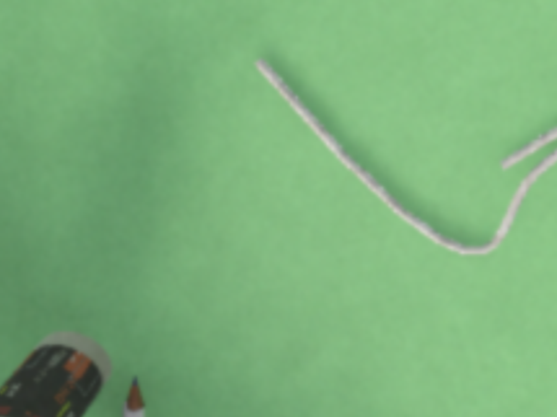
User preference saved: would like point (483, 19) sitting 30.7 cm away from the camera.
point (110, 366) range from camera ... 47.8 cm
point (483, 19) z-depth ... 32.8 cm
